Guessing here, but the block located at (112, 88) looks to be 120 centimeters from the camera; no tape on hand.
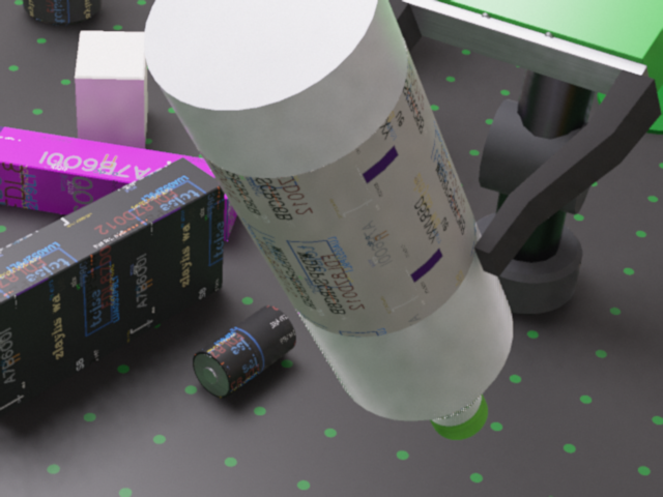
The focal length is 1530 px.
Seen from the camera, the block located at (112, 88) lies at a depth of 110.4 centimeters.
